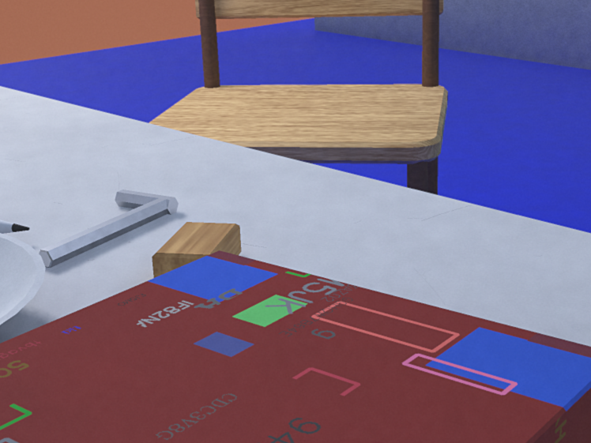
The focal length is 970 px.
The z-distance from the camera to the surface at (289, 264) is 39.5 cm.
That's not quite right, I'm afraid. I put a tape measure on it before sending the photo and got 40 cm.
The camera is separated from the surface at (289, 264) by 40 cm.
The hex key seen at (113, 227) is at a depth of 43.6 cm.
